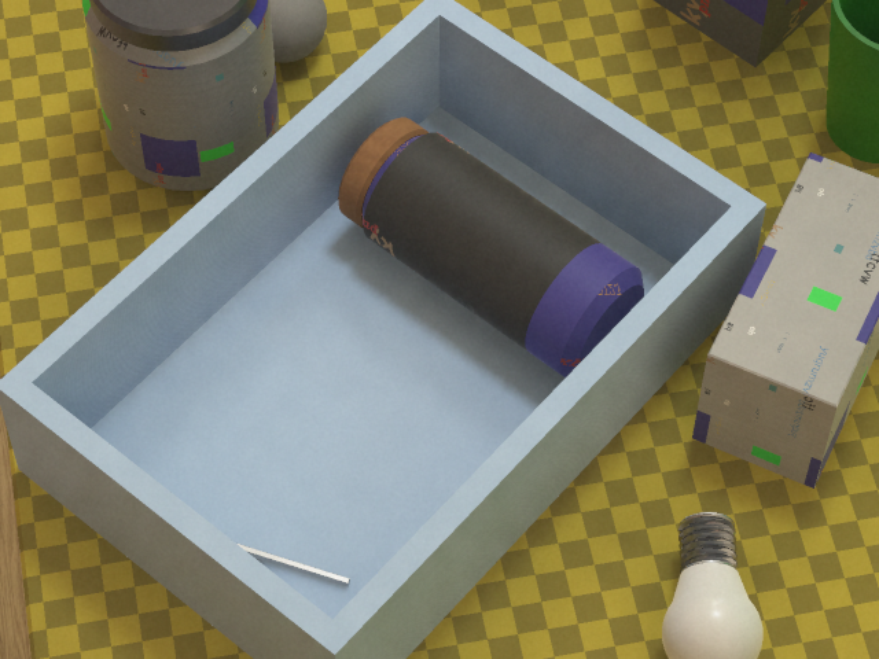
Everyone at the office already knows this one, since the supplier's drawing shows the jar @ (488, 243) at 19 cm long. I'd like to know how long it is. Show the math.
True size ≈ 19.0 cm, as given
No estimate is needed, so the answer is 19.0 cm.
